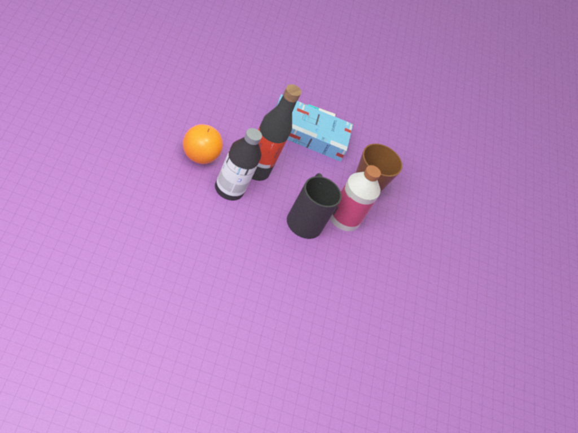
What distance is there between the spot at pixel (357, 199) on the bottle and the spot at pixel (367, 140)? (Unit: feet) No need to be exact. 1 ft
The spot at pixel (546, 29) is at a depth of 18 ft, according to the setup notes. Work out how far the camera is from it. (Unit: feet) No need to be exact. 18 ft
